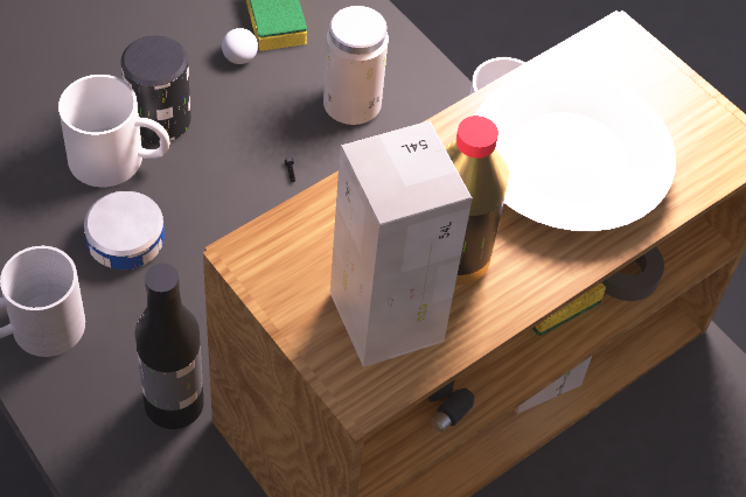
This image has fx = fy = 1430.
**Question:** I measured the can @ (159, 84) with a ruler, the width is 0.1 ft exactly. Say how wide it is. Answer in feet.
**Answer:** 0.1 ft

